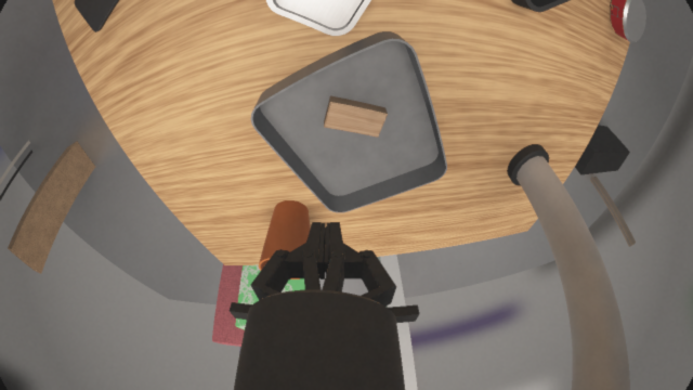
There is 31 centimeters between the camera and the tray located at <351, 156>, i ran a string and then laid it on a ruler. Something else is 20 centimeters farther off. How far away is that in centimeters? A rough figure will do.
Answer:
51
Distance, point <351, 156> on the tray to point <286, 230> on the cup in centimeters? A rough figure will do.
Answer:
13
